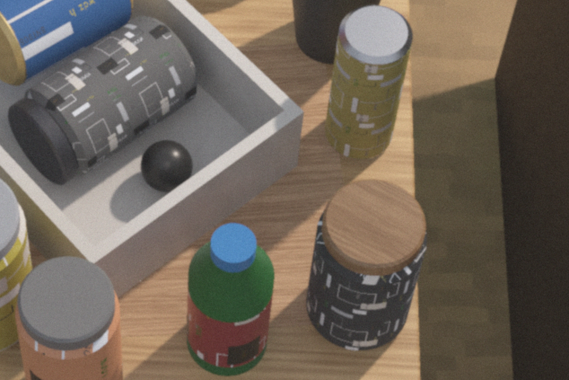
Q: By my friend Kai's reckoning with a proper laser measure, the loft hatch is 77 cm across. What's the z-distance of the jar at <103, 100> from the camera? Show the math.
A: Physical size ≈ 14.6 cm
Opposite edges: (24, 153), (184, 46)
Apparent size = √((184 - 24)² + (153 - 46)²) = 192 px
Focal length ≈ 1690 px
Distance from the camera = focal length · physical size / apparent size = 1690 · 14.6 / 192 = 128.5 cm
